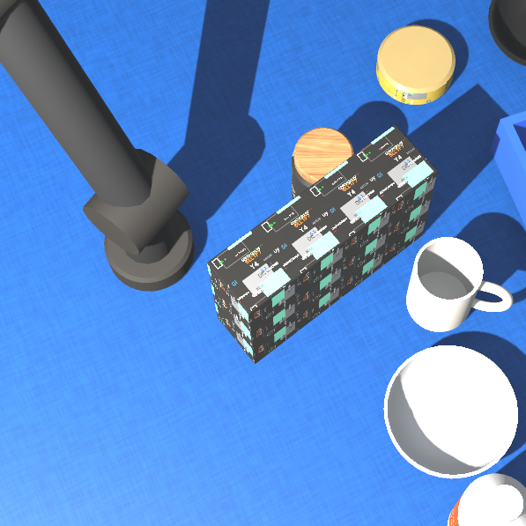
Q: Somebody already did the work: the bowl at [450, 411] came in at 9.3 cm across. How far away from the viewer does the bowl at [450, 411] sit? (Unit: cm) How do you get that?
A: Actual size: about 9.3 cm (from the question)
Opposite edges: (384, 411), (517, 411)
Apparent size = 517 - 384 = 133 px
Focal length: about 1270 px
Distance from the camera = focal length * actual size / apparent size = 1270 * 9.3 / 133 = 88.8 cm
